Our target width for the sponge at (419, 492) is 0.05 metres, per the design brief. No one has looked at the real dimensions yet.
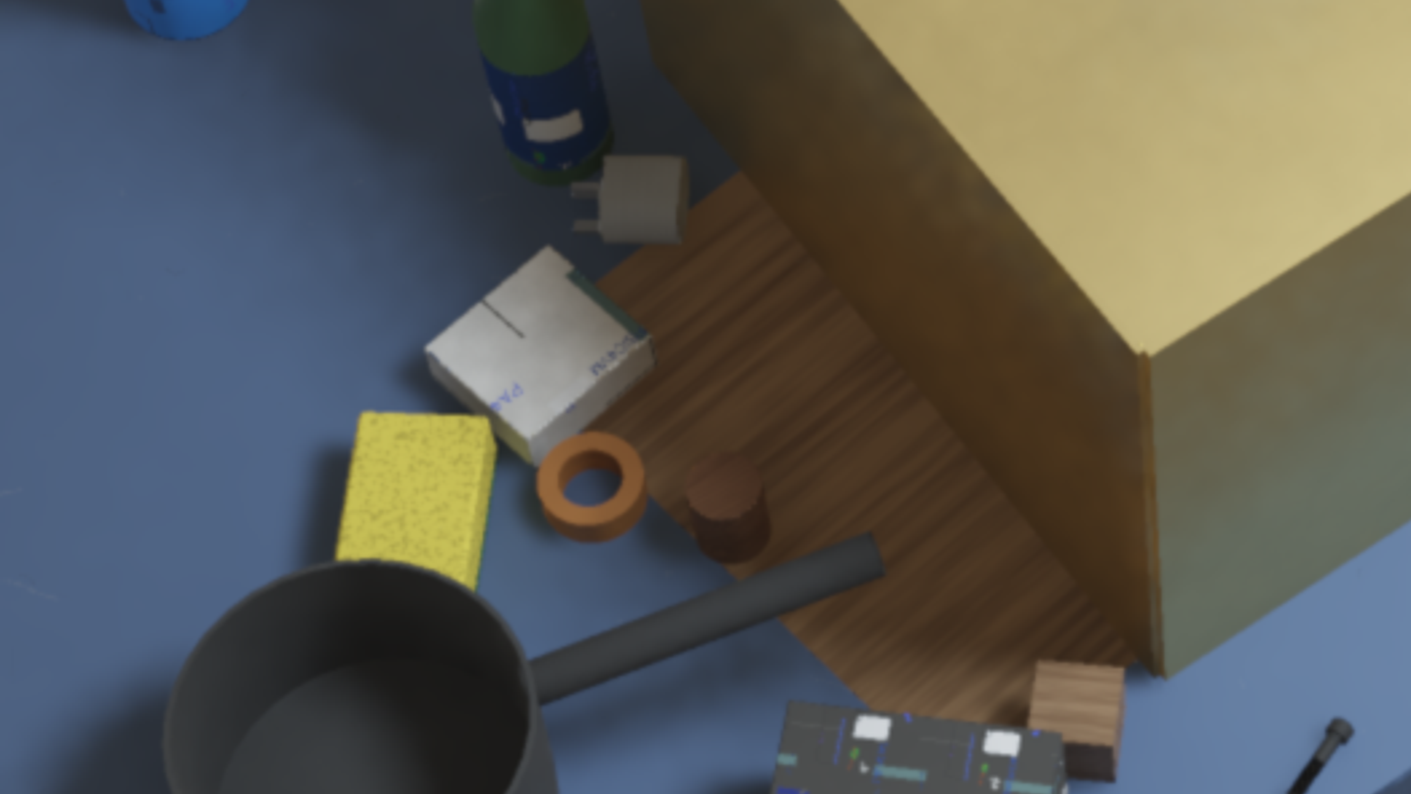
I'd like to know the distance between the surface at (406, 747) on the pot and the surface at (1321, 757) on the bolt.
0.43 metres
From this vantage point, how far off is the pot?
2.23 metres
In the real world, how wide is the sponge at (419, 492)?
0.07 metres
